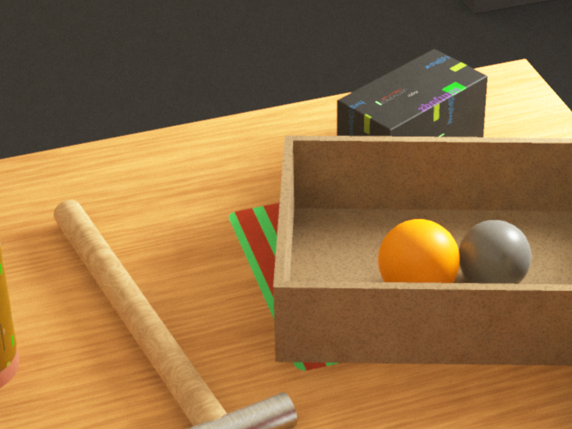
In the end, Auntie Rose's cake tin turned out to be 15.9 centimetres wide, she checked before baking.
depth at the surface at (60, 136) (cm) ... 291.1
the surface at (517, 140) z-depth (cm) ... 126.6
